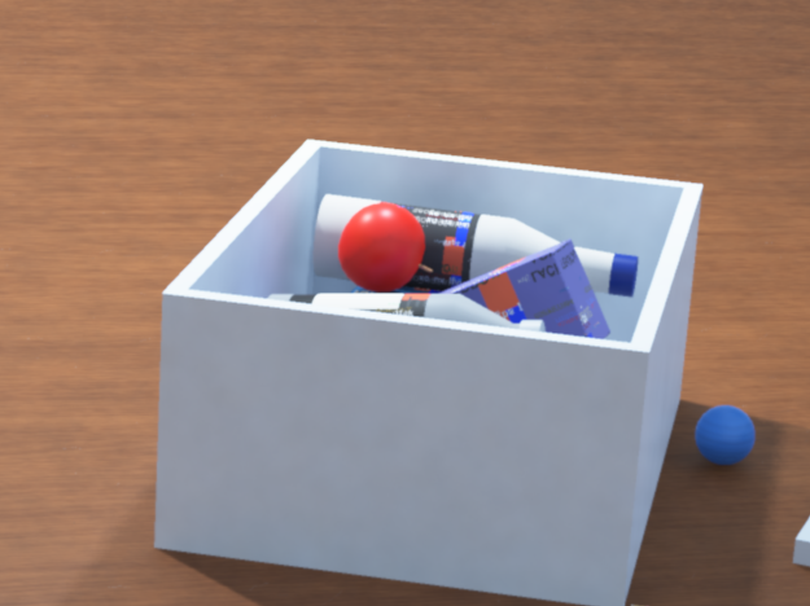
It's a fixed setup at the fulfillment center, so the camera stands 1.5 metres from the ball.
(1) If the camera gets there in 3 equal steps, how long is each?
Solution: 0.5 metres.
